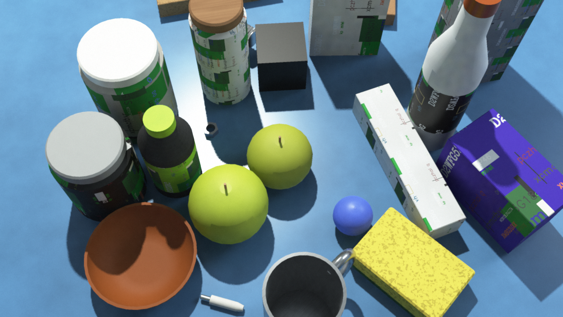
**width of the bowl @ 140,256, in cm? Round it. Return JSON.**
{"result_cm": 11}

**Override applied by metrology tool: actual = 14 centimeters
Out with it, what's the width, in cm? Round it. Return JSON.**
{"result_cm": 14}

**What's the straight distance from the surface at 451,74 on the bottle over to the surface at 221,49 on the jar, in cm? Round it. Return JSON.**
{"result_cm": 29}

